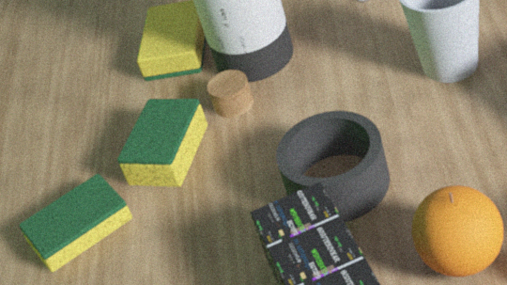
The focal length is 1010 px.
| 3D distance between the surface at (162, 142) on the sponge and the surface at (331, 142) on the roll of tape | 165 millimetres |
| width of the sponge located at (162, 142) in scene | 66 millimetres |
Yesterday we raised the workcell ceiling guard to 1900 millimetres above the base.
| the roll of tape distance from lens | 957 millimetres |
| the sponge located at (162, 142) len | 96 millimetres |
